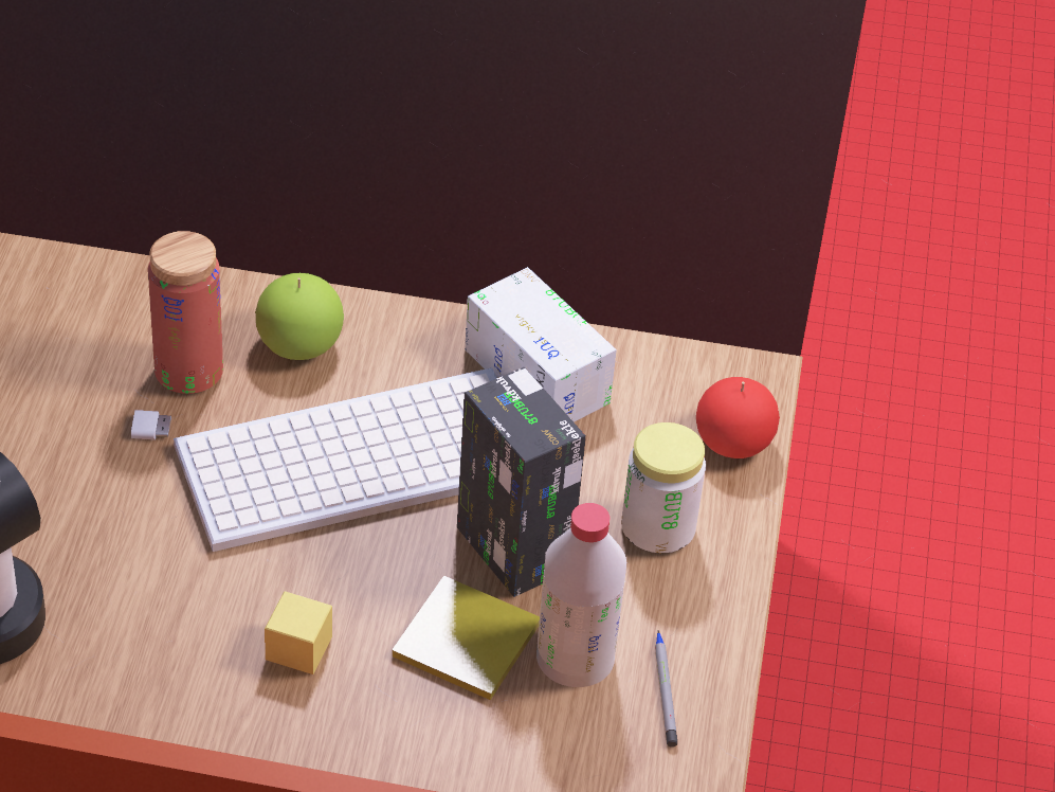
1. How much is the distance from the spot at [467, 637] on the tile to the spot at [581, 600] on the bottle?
0.14 metres
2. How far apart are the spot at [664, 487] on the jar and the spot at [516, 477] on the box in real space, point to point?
0.15 metres
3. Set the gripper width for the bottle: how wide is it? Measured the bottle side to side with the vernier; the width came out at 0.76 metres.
About 0.06 metres, going by the photo. Is 0.76 metres a typo?
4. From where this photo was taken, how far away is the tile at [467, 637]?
2.15 metres
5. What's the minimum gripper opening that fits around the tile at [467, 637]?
0.09 metres
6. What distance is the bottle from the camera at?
2.05 metres
